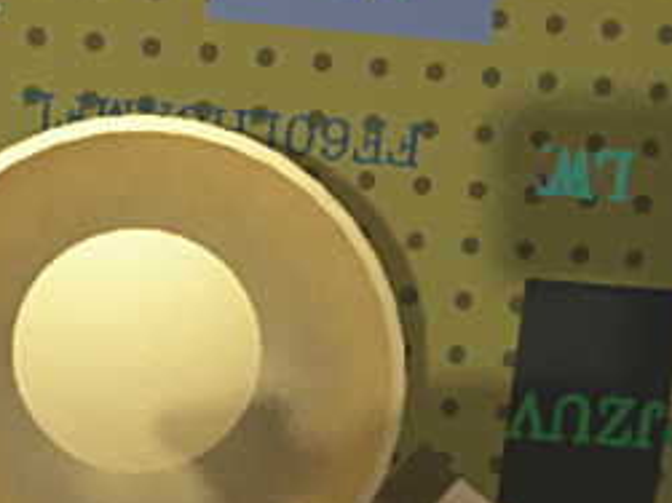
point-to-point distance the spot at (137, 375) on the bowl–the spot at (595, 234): 13 cm
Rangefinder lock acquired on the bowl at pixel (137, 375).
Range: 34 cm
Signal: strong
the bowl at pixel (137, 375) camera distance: 34 cm
